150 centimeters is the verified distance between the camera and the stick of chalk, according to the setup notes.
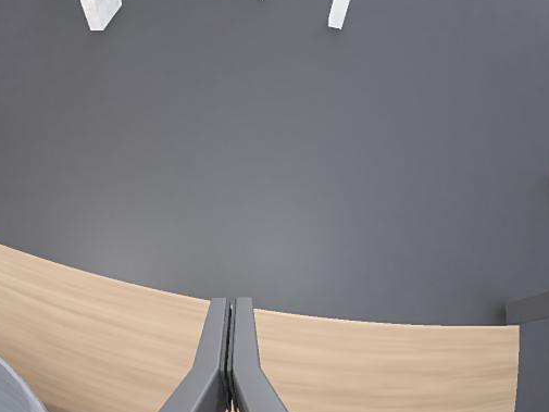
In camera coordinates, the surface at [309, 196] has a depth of 124.9 centimeters.
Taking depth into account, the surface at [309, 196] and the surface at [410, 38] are 127.5 centimeters apart.
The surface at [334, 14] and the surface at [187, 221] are 132.8 centimeters apart.
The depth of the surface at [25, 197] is 112.3 centimeters.
